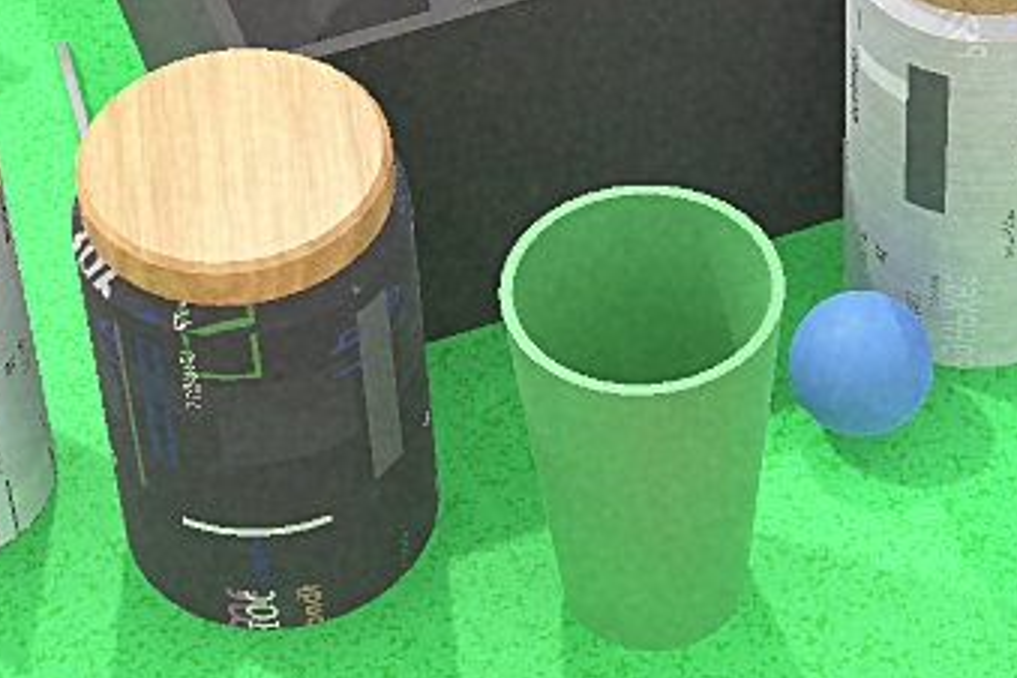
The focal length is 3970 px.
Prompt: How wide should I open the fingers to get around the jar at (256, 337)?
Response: Approximately 8.1 cm

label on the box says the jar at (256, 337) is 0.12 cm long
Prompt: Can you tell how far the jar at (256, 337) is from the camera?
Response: Approximately 96.3 cm

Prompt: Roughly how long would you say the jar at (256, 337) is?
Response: About 15.4 cm, going by the photo. Is 0.12 cm a typo?

